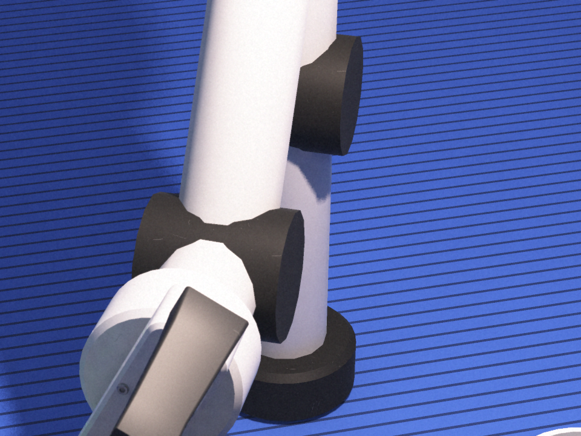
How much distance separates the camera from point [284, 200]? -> 96.9 cm
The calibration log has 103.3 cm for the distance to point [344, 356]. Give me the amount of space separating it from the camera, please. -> 103.3 cm
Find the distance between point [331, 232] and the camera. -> 120.3 cm
